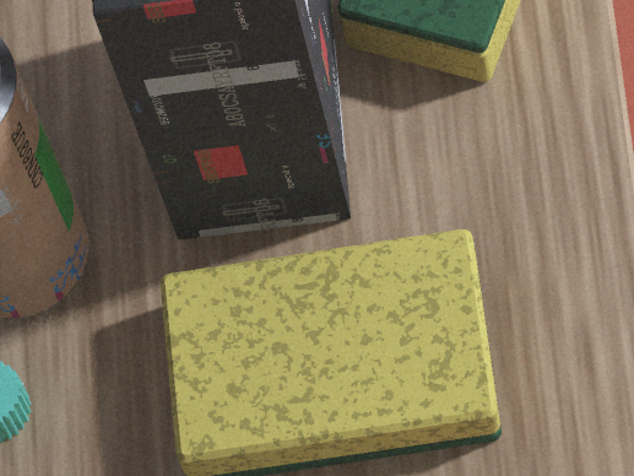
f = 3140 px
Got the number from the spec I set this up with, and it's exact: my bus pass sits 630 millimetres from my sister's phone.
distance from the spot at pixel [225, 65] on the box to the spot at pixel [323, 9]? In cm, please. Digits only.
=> 10.3
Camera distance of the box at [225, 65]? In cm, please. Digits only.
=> 101.5
